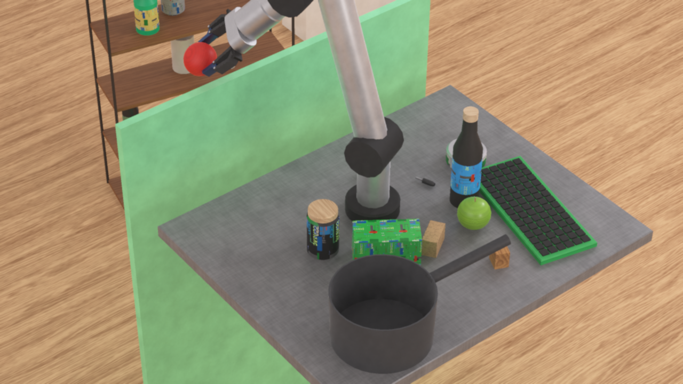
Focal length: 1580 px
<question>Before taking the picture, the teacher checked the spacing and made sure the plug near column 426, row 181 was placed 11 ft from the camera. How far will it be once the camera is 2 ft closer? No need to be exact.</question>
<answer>9 ft.</answer>
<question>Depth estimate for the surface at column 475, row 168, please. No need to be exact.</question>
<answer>11 ft.</answer>
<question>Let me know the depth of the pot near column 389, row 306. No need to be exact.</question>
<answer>10 ft.</answer>
